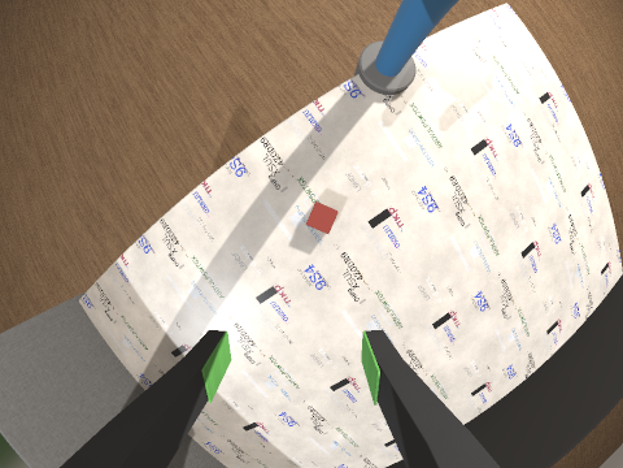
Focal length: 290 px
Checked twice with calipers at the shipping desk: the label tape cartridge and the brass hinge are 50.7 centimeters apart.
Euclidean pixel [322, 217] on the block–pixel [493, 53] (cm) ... 43.8
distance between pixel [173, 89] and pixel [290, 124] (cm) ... 91.7
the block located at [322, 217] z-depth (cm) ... 39.6
